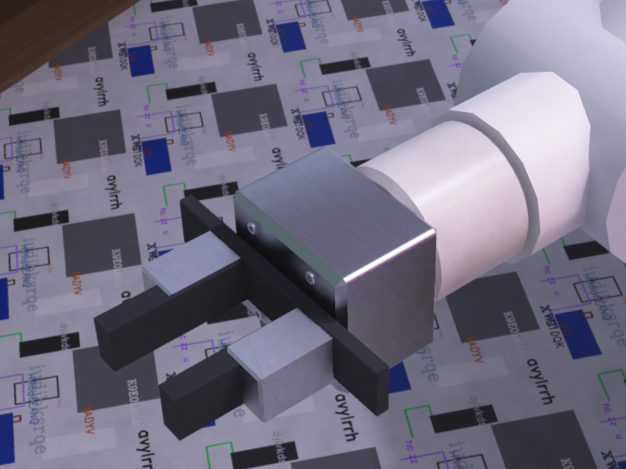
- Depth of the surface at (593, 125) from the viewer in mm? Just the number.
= 561
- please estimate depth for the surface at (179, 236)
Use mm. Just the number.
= 2005
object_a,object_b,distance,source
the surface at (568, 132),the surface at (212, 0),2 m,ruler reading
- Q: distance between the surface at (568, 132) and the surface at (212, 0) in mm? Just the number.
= 2000
